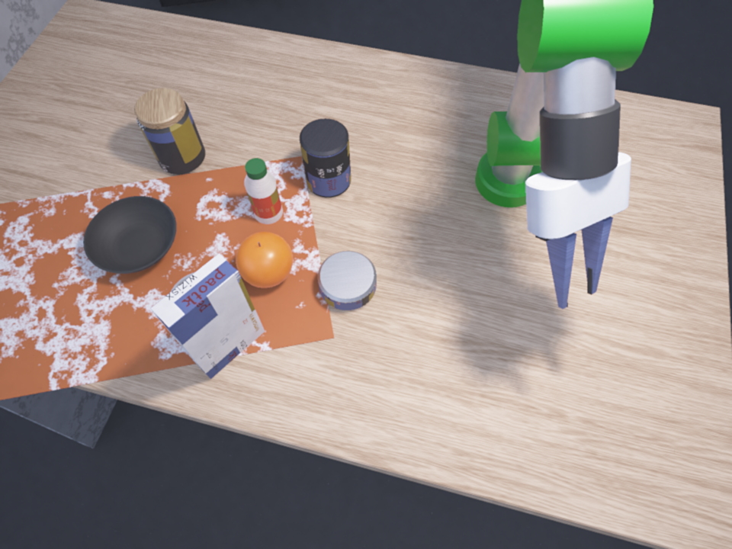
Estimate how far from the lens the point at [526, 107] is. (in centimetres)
73.8 cm
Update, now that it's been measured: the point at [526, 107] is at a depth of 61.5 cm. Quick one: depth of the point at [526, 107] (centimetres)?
61.5 cm
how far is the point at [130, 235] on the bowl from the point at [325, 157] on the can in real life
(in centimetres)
27.8 cm
